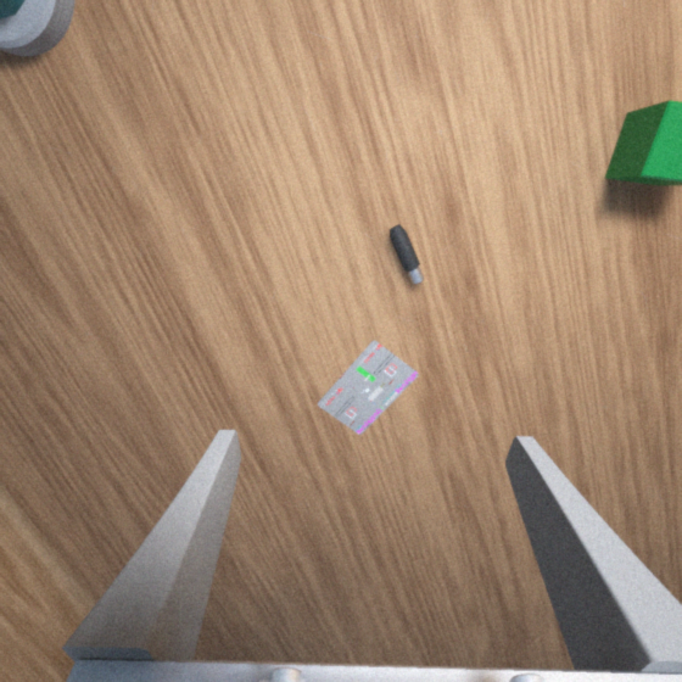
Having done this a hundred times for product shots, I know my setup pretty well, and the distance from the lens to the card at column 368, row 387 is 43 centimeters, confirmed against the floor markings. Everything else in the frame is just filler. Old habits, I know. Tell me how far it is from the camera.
43 centimeters

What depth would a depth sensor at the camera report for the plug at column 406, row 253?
36 centimeters

